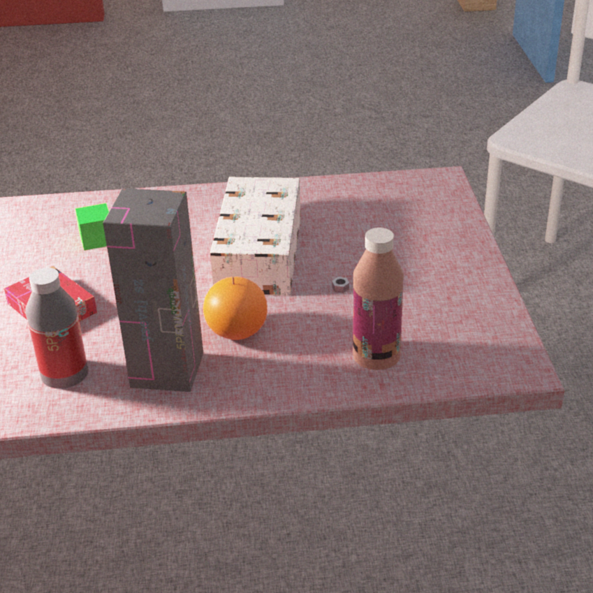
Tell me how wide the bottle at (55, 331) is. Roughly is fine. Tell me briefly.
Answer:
Looks like 5 centimetres.
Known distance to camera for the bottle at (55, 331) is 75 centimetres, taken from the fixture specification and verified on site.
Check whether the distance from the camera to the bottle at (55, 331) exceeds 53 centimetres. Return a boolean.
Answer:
true
